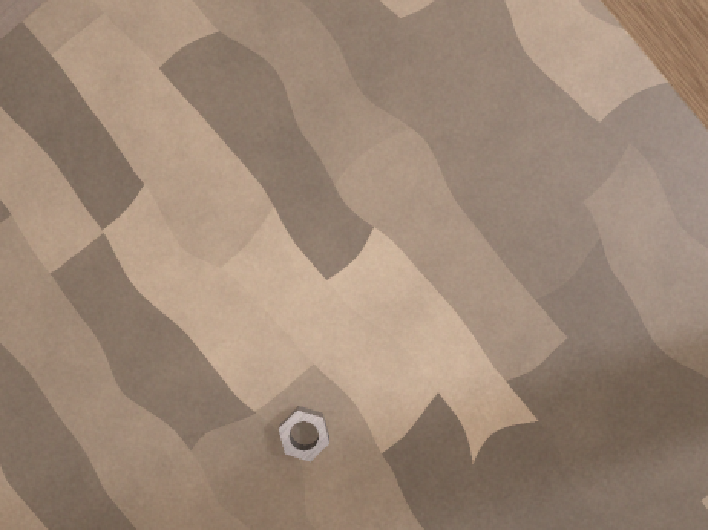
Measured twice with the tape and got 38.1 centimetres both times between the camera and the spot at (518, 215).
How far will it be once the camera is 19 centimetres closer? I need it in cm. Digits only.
19.1
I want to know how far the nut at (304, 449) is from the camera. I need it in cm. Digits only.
36.7
